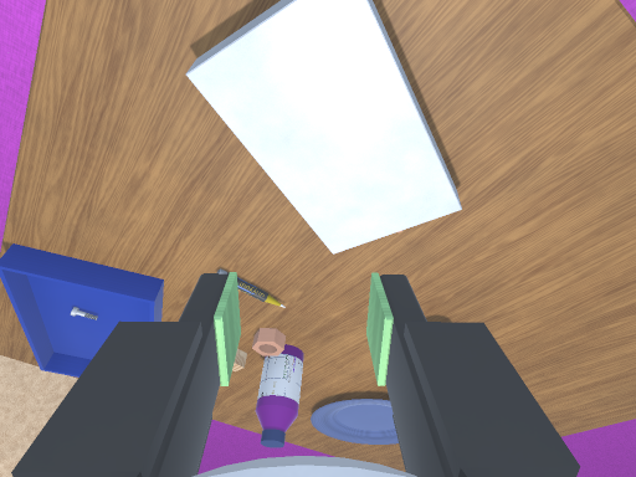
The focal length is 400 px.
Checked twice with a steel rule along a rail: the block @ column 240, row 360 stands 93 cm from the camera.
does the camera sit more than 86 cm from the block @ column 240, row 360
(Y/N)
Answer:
Y
